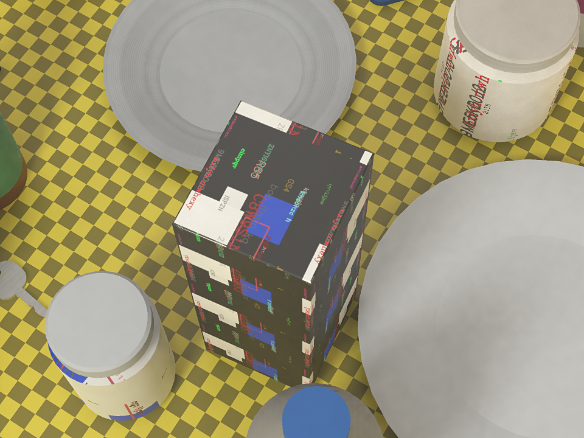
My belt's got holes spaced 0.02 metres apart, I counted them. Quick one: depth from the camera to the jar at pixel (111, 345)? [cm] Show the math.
True size ≈ 6.3 cm
Edges: (57, 366), (162, 326)
Size in the image = √((162 − 57)² + (366 − 326)²) = 112 px
Focal length ≈ 1060 px
Depth = focal length × true size ÷ size in the image = 1060 × 6.3 ÷ 112 = 59.6 cm
